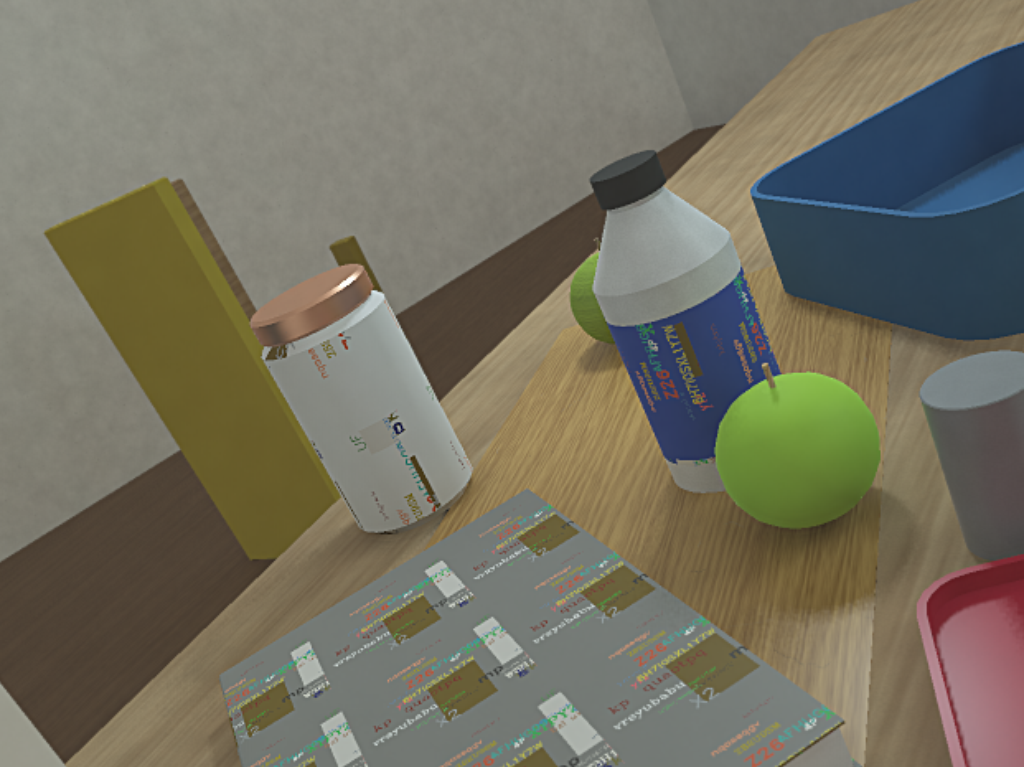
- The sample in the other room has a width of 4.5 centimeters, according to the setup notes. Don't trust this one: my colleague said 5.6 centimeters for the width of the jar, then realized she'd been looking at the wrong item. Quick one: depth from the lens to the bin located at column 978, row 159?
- 71 centimeters
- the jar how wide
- 7 centimeters
